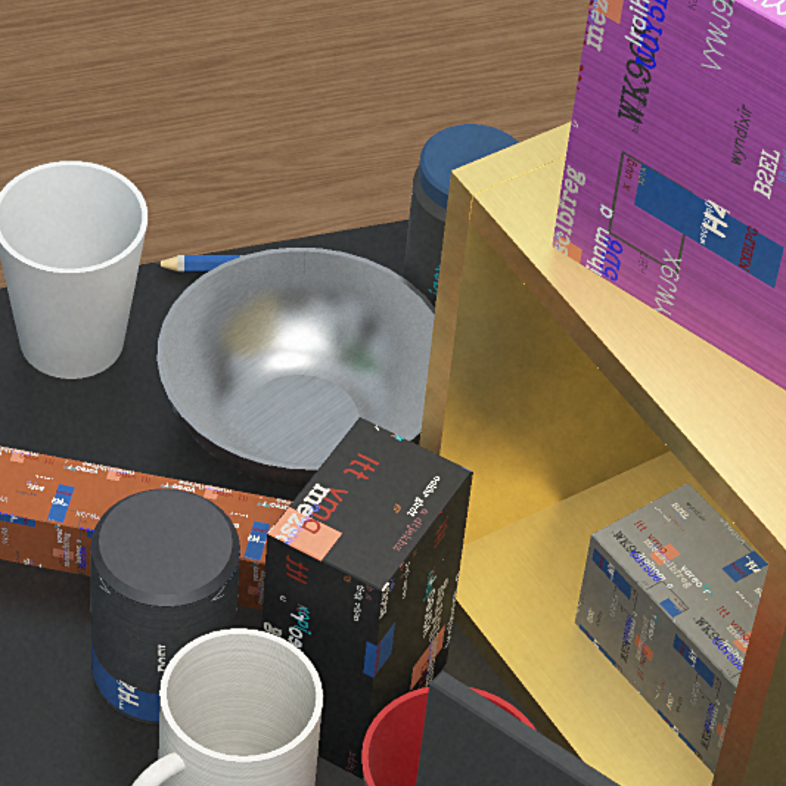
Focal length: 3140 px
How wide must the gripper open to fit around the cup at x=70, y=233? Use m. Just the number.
0.07
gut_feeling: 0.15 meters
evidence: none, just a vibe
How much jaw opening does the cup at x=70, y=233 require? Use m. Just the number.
0.07
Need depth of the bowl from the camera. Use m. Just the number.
1.77
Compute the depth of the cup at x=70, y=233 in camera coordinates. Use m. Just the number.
1.76
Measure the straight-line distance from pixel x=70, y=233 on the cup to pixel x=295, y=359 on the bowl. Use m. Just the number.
0.15
